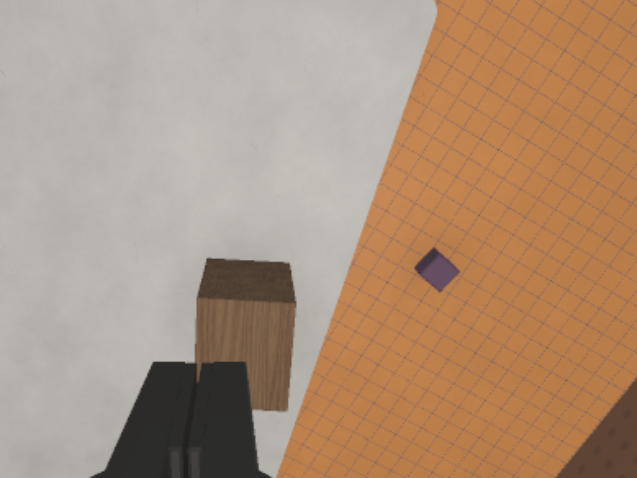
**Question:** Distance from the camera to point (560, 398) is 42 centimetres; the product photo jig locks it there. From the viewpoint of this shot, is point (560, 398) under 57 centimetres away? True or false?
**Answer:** True

